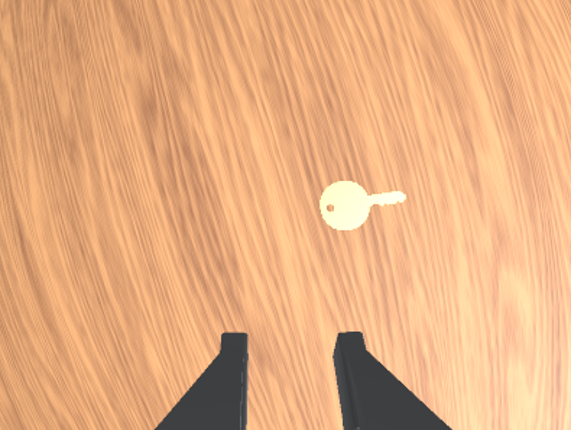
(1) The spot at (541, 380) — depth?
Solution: 18.3 cm
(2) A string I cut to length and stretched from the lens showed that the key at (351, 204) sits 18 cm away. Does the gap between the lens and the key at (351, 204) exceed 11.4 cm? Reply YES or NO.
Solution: YES
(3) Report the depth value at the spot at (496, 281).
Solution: 17.6 cm
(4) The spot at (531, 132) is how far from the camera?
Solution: 16.9 cm
